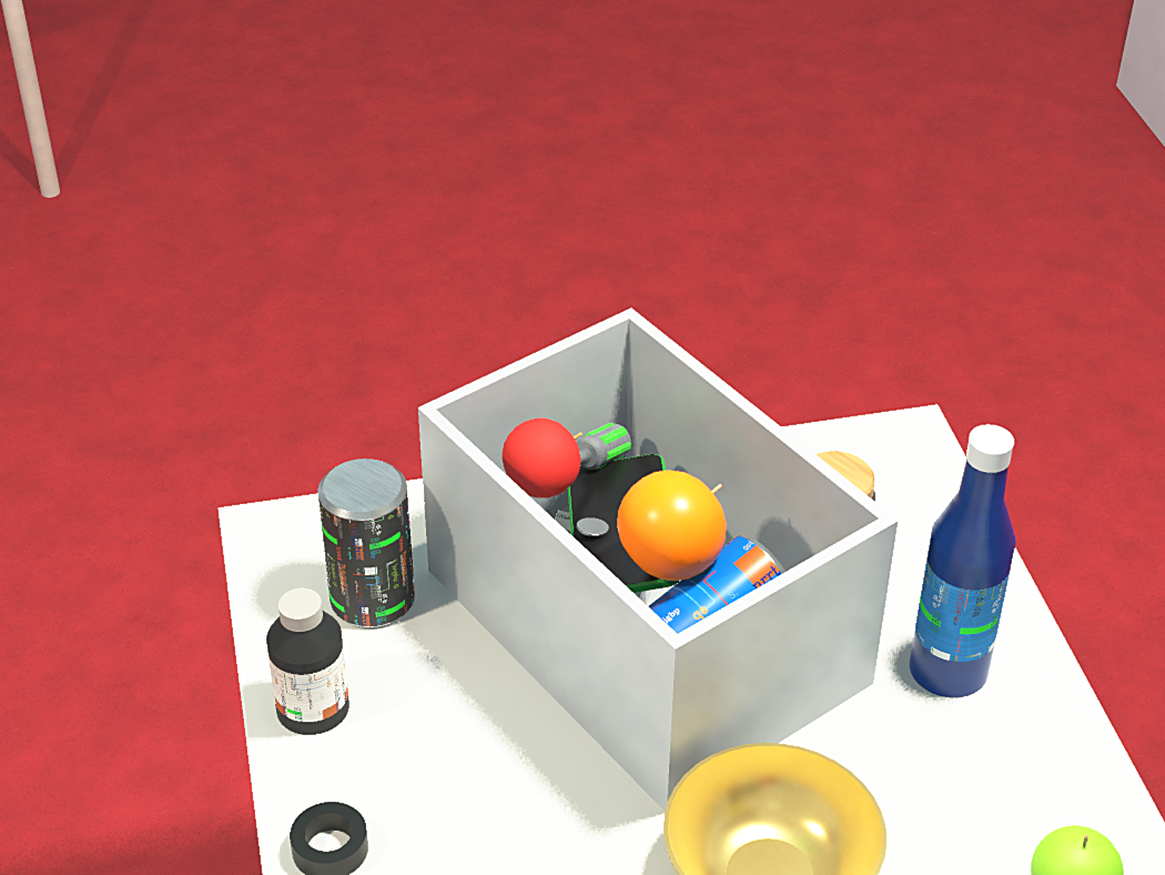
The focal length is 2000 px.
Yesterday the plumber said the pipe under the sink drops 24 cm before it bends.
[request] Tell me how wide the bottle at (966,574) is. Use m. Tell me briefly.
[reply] Approximately 0.06 m.
